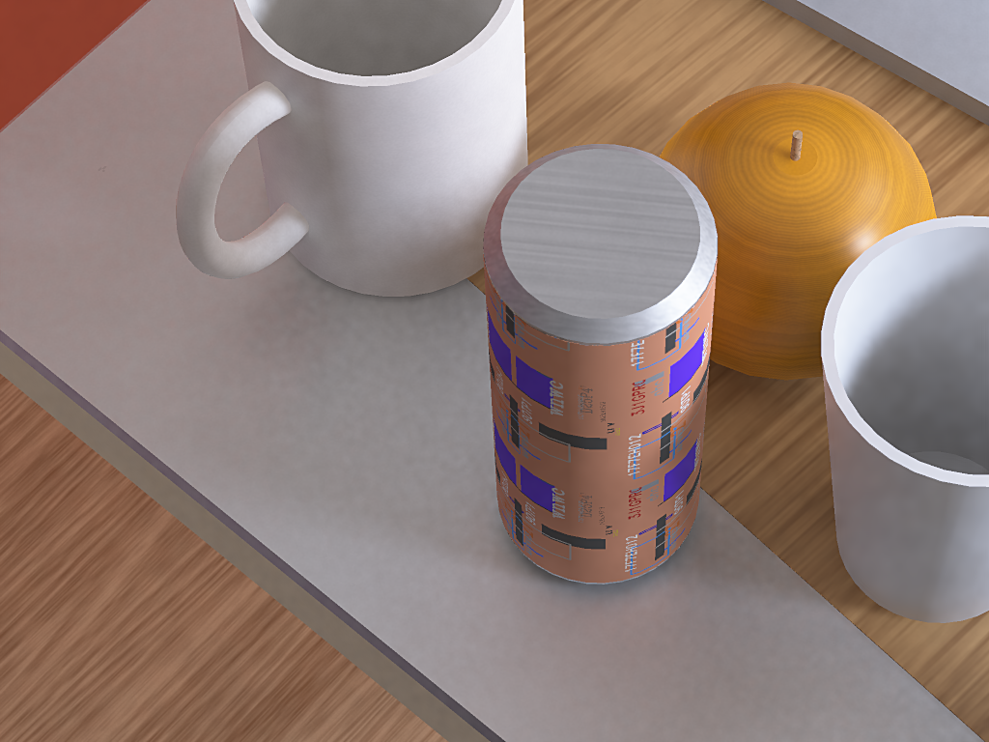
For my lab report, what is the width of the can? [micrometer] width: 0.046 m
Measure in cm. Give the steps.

Physical span = 4.6 cm (your figure)
Answer: 4.6 cm
